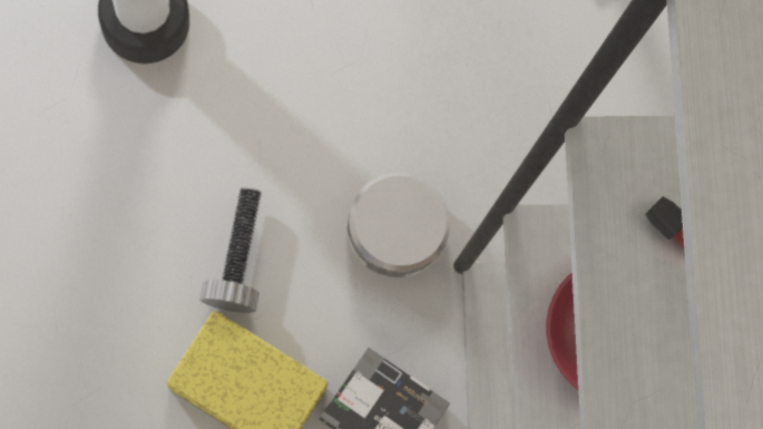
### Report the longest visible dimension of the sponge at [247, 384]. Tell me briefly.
The overall length of the sponge at [247, 384] works out to 11.3cm.

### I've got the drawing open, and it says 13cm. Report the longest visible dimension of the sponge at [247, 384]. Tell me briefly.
Along its longest axis, the sponge at [247, 384] measures 13cm.

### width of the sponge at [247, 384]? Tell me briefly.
The true width of the sponge at [247, 384] is 8.6cm.

